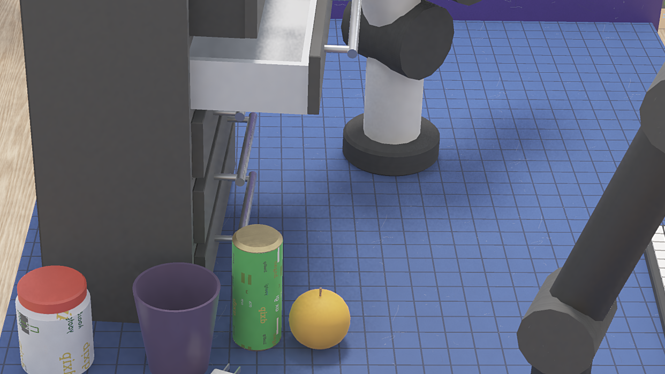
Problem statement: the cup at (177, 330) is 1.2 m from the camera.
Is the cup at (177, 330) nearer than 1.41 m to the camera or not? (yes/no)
Yes

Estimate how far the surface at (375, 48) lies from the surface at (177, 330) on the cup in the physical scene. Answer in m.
Approximately 0.42 m

